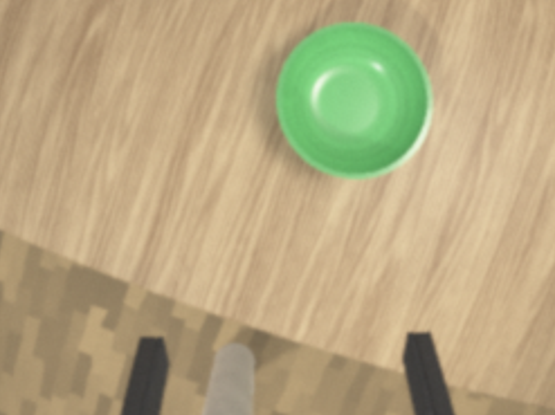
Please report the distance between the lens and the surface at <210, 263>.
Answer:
That's 32.6 centimeters.
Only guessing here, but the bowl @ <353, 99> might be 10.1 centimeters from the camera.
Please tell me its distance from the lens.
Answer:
31.4 centimeters or so.
